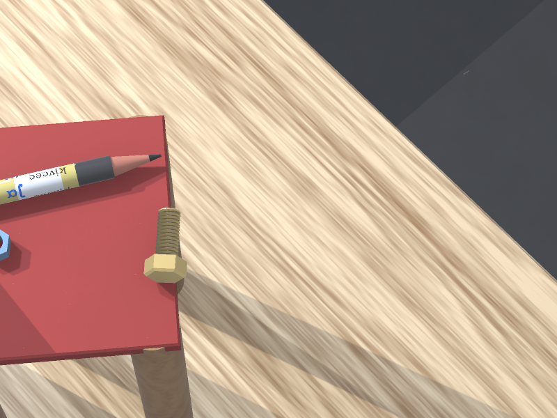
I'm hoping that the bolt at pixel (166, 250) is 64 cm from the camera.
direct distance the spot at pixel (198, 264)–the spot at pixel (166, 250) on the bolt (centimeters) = 20.4
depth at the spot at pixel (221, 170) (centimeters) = 92.1
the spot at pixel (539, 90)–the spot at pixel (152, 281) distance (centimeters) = 104.7
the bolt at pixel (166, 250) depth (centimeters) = 69.6
